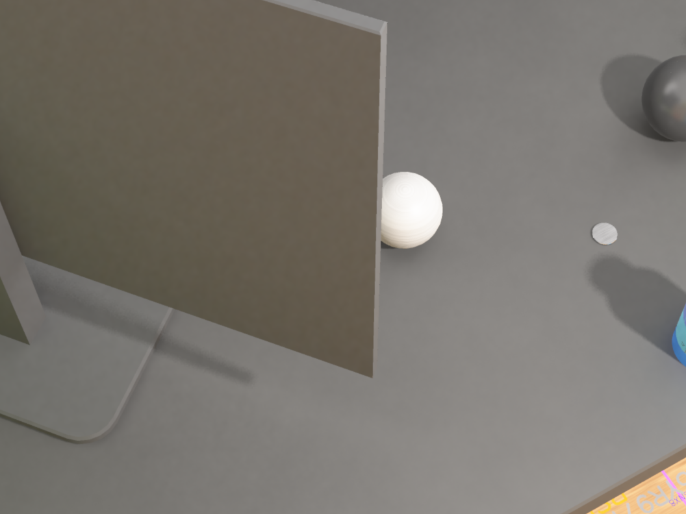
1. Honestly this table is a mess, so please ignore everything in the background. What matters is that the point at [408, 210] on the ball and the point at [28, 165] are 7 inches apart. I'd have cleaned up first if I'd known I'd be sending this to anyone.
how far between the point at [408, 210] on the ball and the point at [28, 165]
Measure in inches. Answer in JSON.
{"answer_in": 7}
